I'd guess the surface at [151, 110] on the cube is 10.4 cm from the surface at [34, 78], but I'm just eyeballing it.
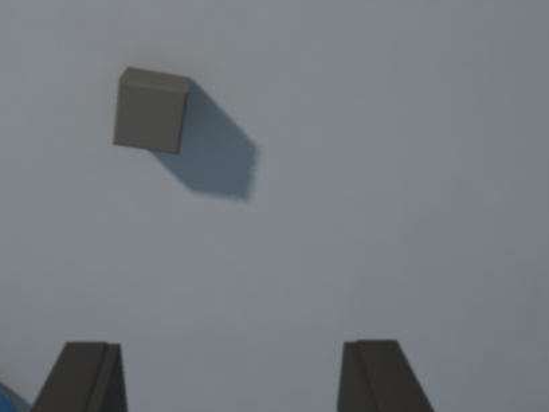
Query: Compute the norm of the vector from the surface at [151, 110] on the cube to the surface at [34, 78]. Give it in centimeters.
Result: 5.2 cm
